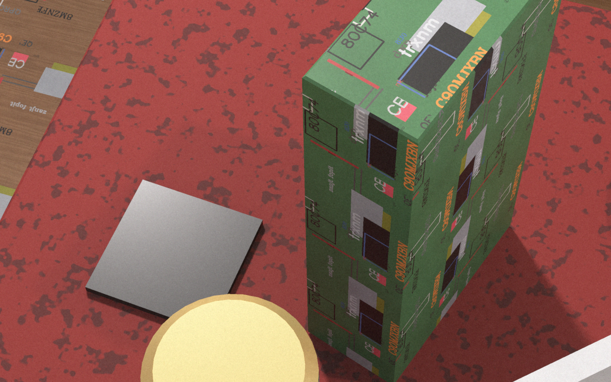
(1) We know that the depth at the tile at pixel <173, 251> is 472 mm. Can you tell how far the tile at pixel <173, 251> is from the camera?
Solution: 472 mm
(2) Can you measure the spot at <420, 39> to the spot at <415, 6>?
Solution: 11 mm
